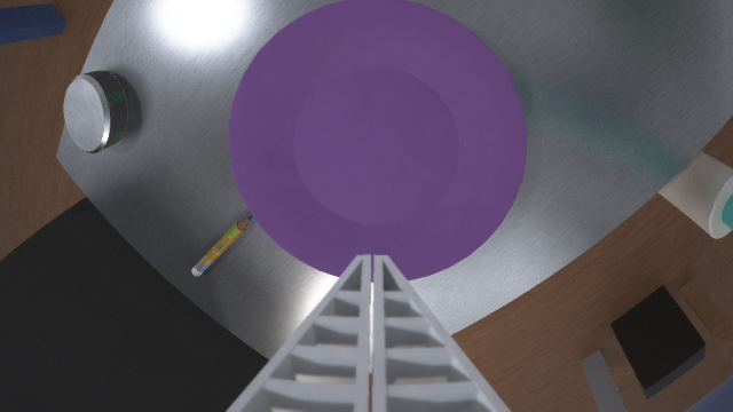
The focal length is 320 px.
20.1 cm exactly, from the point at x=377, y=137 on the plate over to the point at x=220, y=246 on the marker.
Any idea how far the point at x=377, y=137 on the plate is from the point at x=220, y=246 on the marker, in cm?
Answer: 20.1
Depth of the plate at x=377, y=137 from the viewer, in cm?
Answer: 26.1
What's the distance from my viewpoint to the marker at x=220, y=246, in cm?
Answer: 32.1
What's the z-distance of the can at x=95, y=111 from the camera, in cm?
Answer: 23.5
